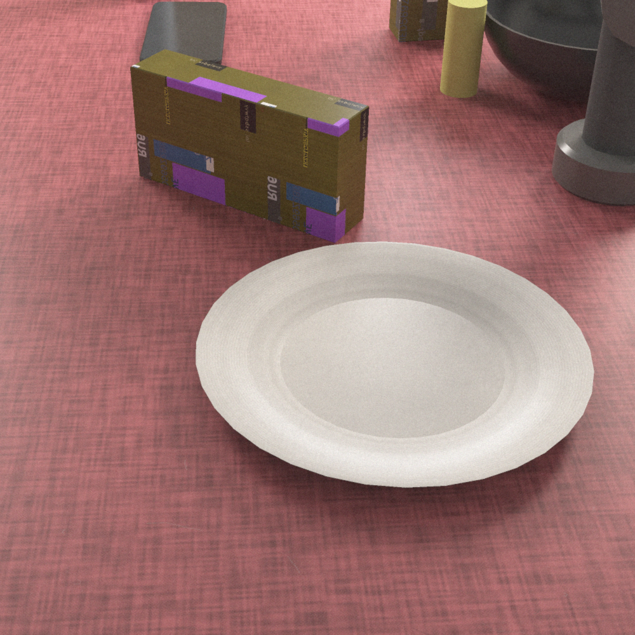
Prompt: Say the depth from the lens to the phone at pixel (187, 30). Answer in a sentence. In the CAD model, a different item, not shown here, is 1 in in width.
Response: Relative to the camera, the phone at pixel (187, 30) sits at a depth of 42.3 in.

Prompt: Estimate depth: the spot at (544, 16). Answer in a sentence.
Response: The z-distance from the camera to the spot at (544, 16) is 41.5 in.

